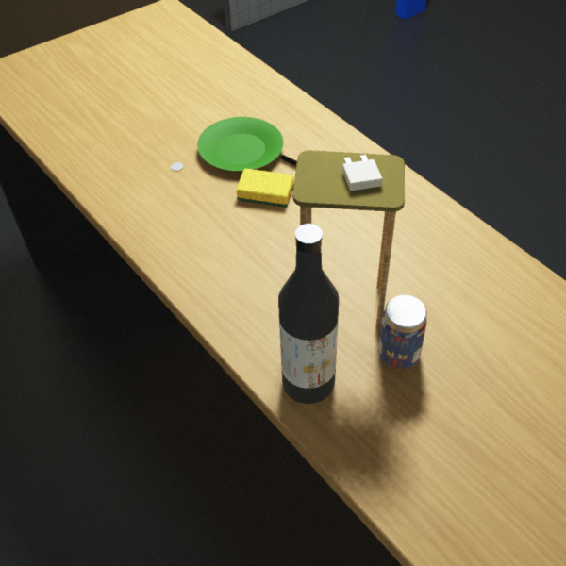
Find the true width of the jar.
6 centimetres
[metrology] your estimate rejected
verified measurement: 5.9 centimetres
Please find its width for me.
5.9 centimetres
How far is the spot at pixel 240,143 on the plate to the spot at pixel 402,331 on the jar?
57.1 centimetres
